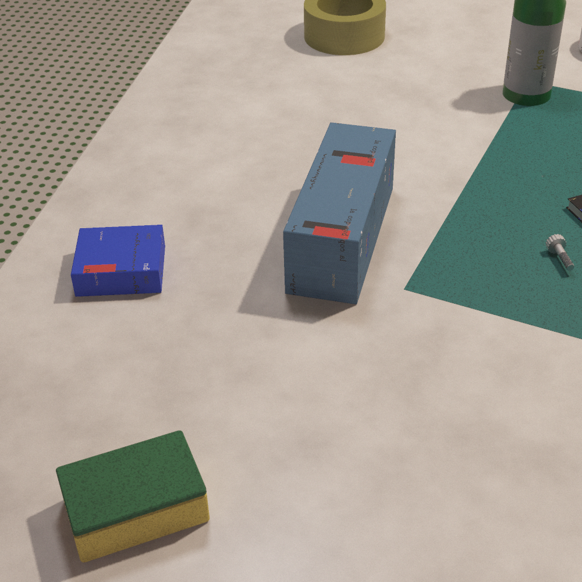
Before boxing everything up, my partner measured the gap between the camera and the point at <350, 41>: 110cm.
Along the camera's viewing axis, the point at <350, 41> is 110cm out.
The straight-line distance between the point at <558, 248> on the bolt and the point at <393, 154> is 17cm.
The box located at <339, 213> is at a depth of 77cm.
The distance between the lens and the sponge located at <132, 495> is 61cm.
